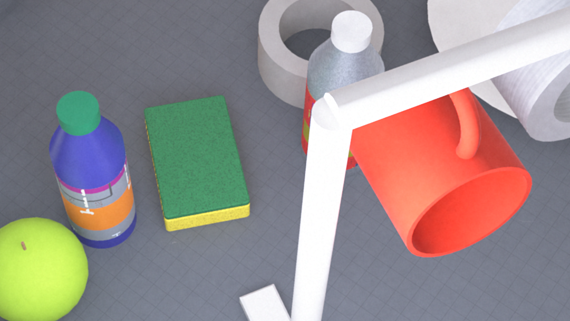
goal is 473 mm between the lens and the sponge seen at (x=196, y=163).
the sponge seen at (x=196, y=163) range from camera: 892 mm
